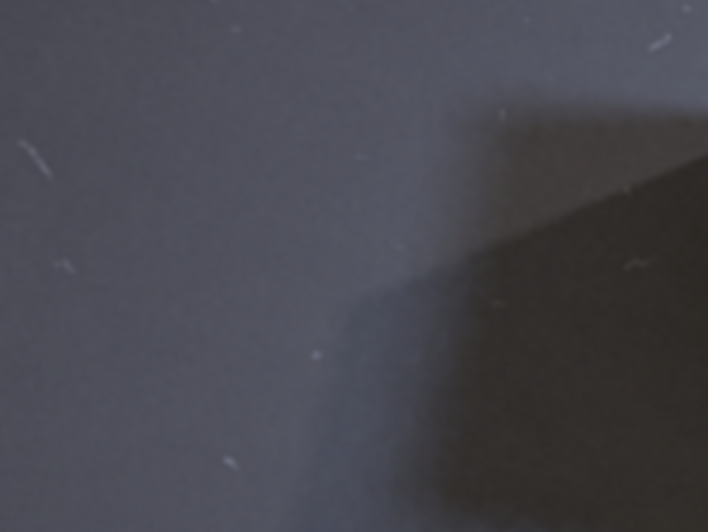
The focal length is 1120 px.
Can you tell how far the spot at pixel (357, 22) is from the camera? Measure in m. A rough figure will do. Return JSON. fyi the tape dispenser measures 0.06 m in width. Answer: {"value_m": 0.25}
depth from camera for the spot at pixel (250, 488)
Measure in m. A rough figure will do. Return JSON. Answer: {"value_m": 0.21}
